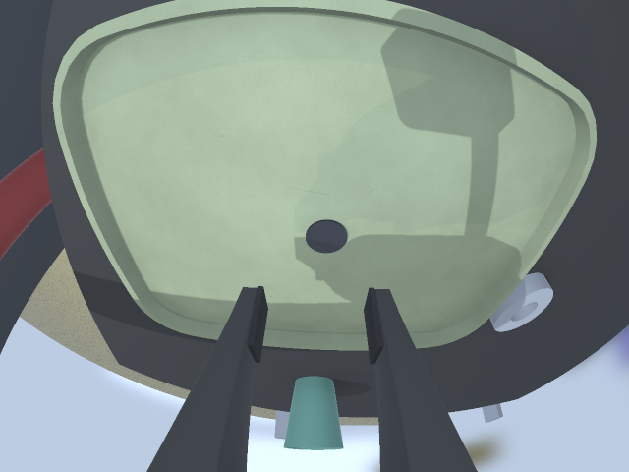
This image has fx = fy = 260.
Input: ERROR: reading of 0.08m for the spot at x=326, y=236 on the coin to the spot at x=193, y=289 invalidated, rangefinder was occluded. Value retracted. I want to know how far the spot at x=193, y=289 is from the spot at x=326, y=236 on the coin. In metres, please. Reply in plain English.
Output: Estimated: 0.12m.
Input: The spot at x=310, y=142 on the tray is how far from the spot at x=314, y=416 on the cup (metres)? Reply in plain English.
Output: They're about 0.3m apart.
